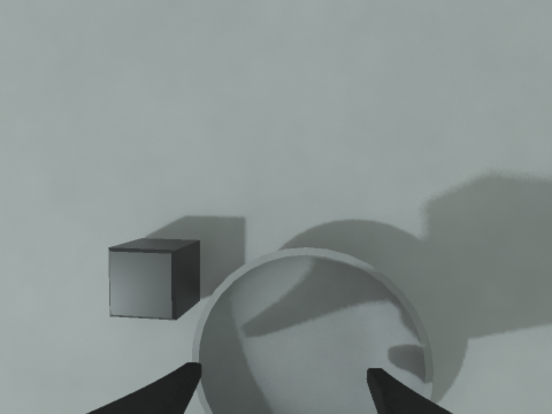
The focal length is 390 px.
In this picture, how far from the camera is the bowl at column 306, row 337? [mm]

~176 millimetres

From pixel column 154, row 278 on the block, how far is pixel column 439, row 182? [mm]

~125 millimetres

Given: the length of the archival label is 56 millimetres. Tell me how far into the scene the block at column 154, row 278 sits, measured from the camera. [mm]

~160 millimetres

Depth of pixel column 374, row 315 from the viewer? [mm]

~169 millimetres

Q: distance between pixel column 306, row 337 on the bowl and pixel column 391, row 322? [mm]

~39 millimetres

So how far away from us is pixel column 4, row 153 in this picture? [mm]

~201 millimetres

